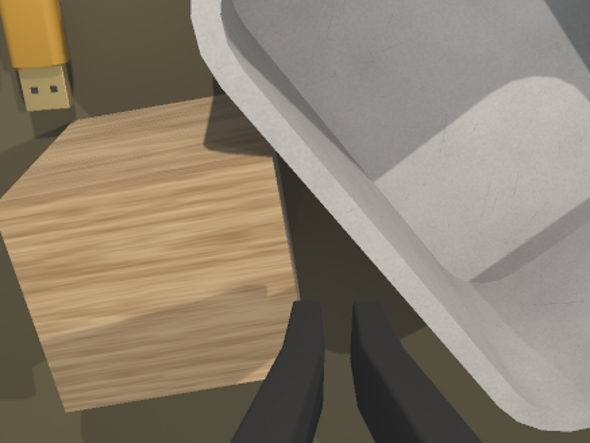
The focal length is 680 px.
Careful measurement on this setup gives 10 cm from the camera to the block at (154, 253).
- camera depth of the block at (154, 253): 10 cm
